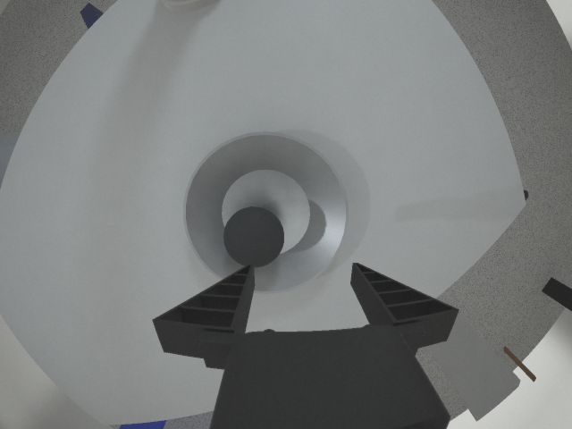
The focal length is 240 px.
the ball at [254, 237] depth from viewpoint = 188 mm
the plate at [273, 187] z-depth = 235 mm
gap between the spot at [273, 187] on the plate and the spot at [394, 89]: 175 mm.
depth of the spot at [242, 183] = 234 mm
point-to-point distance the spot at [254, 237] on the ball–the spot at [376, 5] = 305 mm
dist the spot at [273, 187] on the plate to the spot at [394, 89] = 175 mm
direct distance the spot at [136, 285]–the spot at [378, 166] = 337 mm
